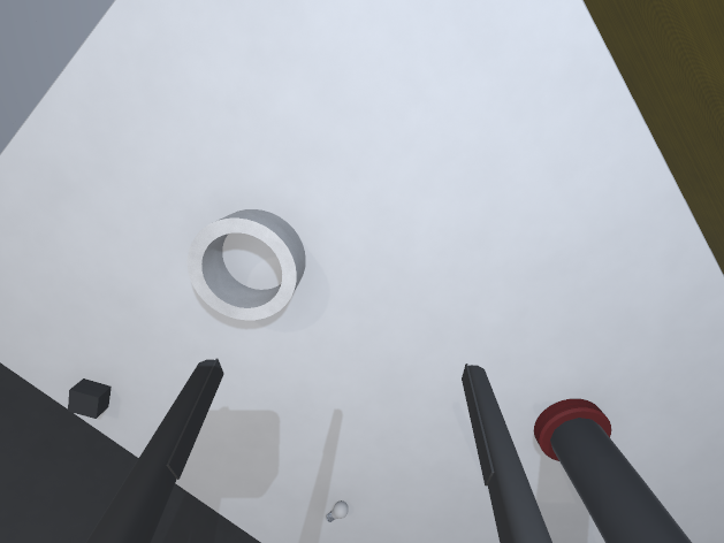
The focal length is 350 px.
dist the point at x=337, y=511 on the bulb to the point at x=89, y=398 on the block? 0.352 m
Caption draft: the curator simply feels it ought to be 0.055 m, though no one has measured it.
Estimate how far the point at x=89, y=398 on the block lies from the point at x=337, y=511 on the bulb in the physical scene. 0.352 m
